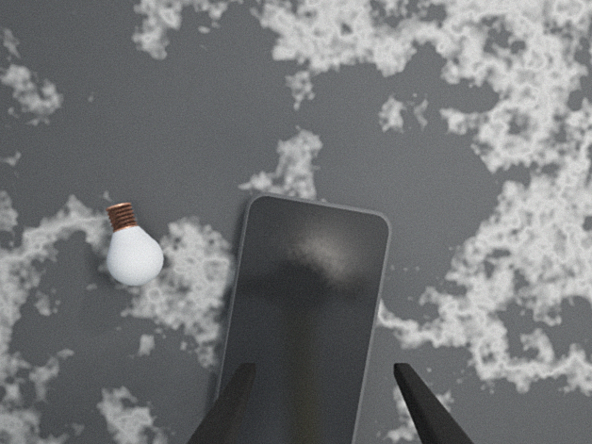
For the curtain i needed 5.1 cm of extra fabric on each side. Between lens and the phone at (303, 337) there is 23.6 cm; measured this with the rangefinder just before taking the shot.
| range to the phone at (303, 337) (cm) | 23.6 |
